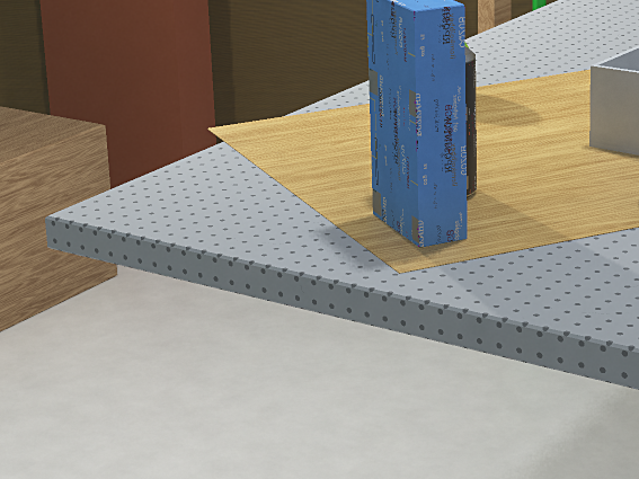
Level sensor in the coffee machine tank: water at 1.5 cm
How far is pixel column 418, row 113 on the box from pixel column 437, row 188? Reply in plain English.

Straight-line distance, pixel column 418, row 113 on the box to pixel column 437, row 188: 6 cm.

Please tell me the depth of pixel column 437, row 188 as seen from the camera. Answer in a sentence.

Measured from the camera, pixel column 437, row 188 is 127 cm away.

